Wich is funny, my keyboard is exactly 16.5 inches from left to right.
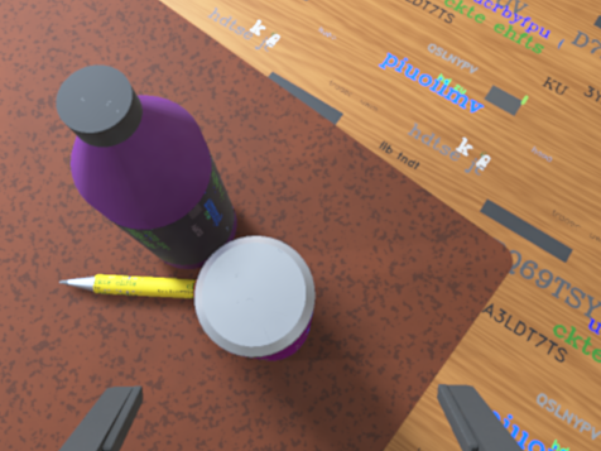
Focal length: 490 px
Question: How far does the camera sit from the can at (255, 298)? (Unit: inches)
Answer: 8.2

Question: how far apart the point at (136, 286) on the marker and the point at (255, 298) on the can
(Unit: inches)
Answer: 6.1

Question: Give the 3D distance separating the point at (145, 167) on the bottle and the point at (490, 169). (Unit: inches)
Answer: 10.4

